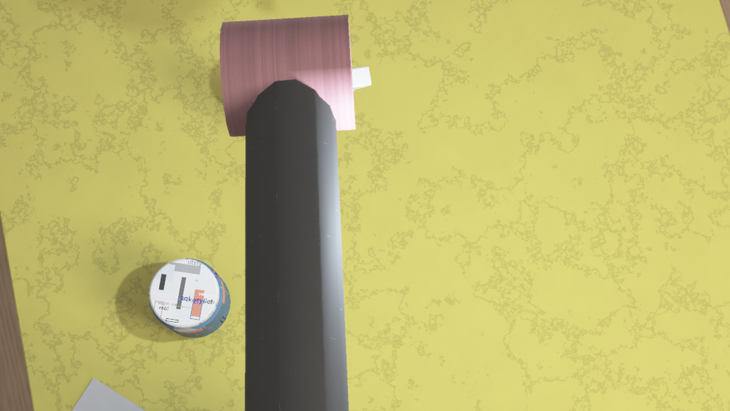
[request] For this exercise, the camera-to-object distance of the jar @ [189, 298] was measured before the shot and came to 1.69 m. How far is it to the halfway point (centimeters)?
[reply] 84.5 cm
